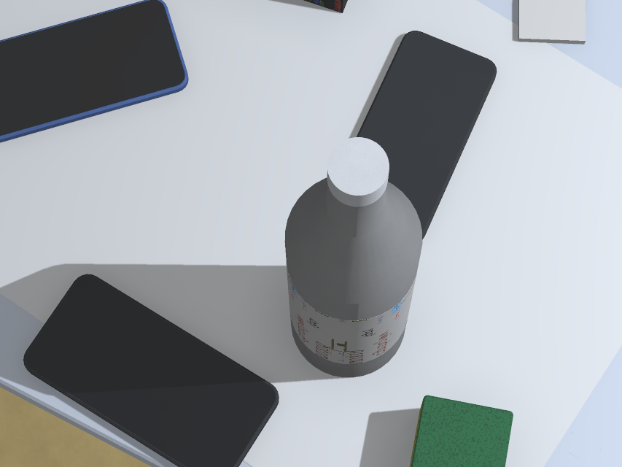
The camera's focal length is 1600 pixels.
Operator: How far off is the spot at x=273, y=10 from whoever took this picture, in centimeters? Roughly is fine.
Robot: About 113 cm
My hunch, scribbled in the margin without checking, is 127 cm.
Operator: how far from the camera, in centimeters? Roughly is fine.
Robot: About 113 cm
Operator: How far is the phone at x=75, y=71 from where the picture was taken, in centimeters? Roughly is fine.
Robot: About 110 cm
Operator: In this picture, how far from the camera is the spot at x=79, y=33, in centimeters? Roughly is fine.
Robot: About 111 cm
